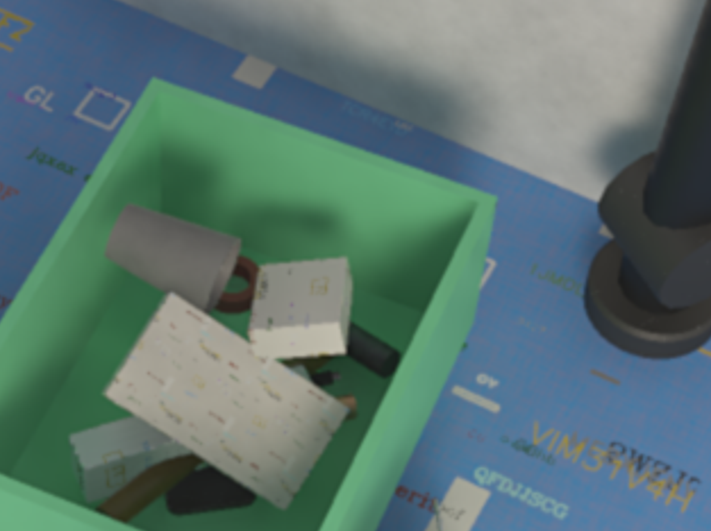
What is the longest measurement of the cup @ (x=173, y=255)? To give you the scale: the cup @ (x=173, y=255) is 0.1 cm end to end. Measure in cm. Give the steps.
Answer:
0.1 cm can't be right, so I'll go by the picture.
Depth ≈ 159.7 cm
Endpoints: (115, 223), (225, 278)
Size in pixels = √((225 − 115)² + (278 − 223)²) = 123 px
Focal length ≈ 2080 px
Actual size = depth × size in pixels / focal length = 159.7 × 123 / 2080 = 9.4 cm
